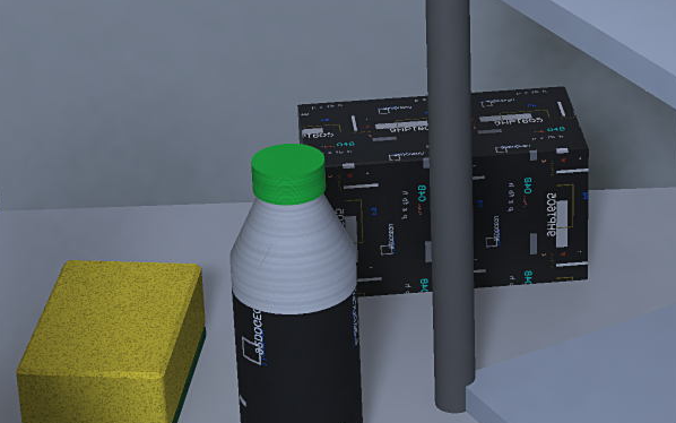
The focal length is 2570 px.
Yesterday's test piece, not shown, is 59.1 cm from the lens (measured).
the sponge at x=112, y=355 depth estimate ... 112.2 cm
